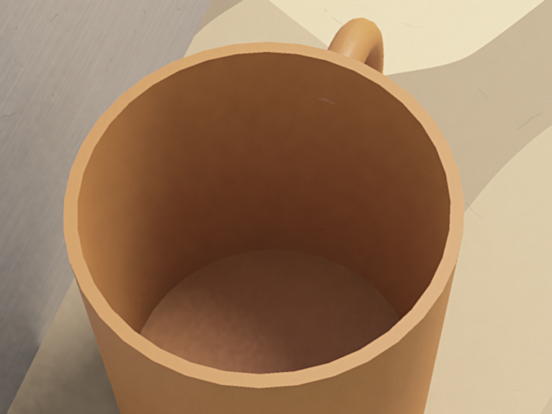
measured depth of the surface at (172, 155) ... 32.8 cm
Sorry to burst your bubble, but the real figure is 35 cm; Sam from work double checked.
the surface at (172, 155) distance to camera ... 35 cm
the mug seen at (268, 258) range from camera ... 41.3 cm
